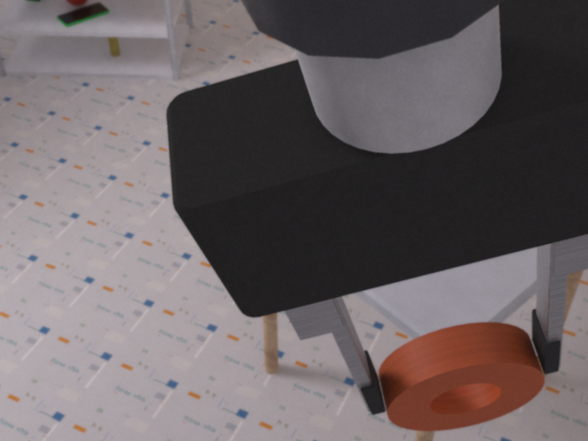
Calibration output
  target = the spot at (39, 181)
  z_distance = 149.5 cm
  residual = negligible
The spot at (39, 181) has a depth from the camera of 149.5 cm.
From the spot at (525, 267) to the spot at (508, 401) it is 64.3 cm.
